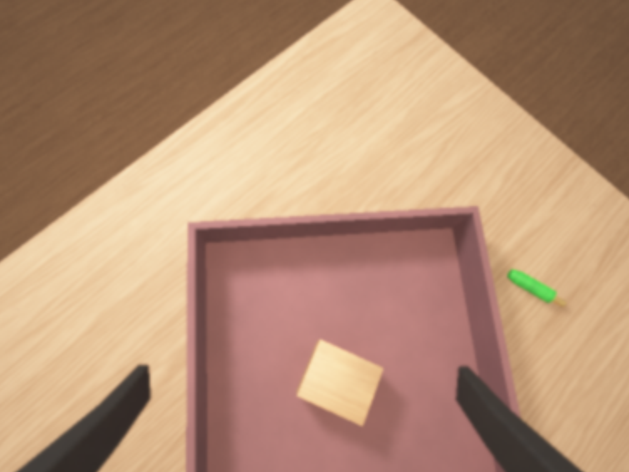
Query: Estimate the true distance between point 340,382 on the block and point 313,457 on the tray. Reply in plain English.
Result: Estimated: 5.9 centimeters.
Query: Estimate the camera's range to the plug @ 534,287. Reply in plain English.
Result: 29.7 centimeters from the camera.
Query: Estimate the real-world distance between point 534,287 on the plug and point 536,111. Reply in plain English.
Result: I get 116.3 centimeters.
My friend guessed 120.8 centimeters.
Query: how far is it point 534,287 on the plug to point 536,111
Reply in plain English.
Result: I'd say 116.3 centimeters.
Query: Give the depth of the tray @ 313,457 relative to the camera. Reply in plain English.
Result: I'd estimate 26.4 centimeters.
